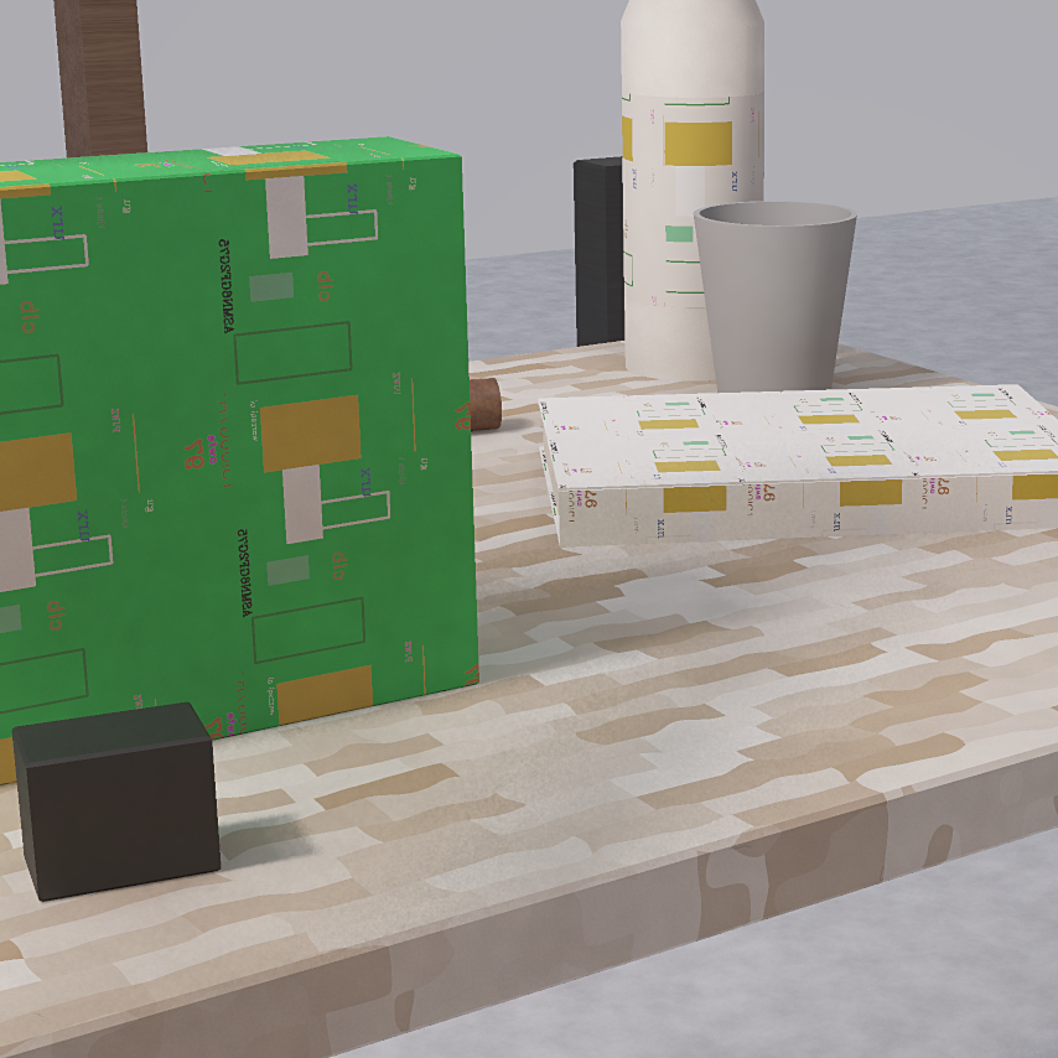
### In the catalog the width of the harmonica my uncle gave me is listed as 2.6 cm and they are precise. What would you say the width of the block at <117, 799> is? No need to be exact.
approx. 5 cm

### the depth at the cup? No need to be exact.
approx. 113 cm

